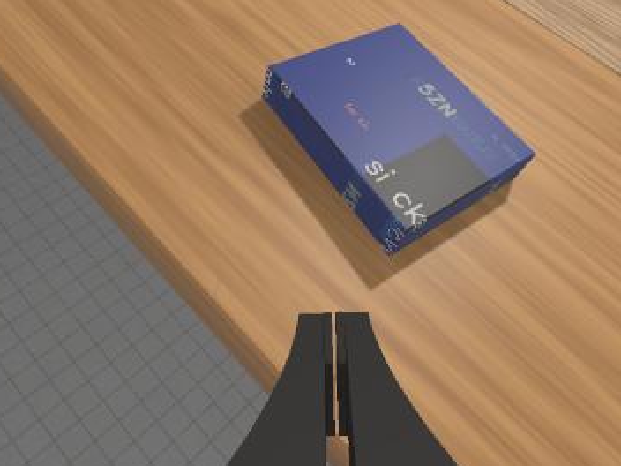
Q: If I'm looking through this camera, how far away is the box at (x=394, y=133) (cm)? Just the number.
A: 23.8
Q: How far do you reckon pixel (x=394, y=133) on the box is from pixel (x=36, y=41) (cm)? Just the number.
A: 18.5
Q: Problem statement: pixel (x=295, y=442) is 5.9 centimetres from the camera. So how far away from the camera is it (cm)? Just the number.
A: 5.9
